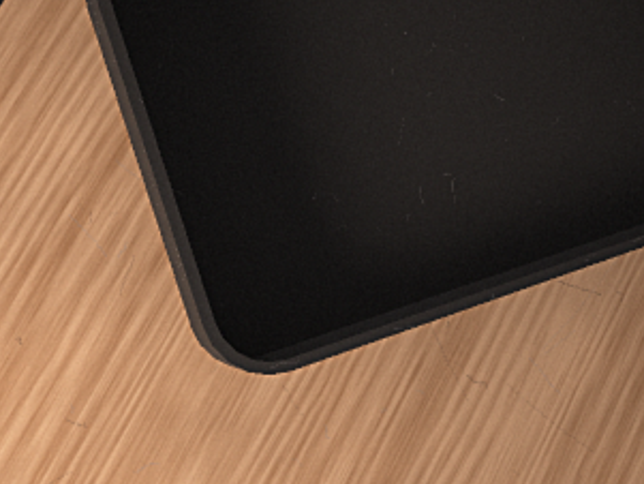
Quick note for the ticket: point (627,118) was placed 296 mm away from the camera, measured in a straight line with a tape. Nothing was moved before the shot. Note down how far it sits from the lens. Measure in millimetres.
296 mm

